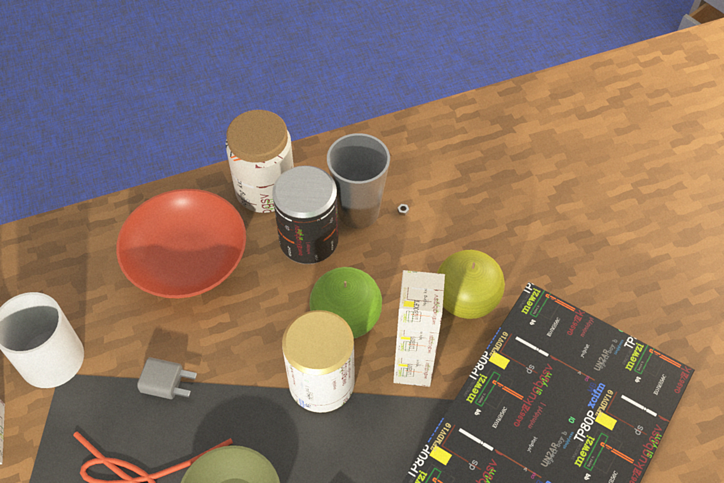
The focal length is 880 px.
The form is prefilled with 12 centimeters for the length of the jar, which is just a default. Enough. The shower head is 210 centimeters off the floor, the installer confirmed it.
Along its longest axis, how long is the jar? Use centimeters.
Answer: 13 centimeters
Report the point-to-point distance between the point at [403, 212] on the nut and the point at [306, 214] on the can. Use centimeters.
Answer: 17 centimeters
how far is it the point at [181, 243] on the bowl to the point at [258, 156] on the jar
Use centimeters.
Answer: 16 centimeters
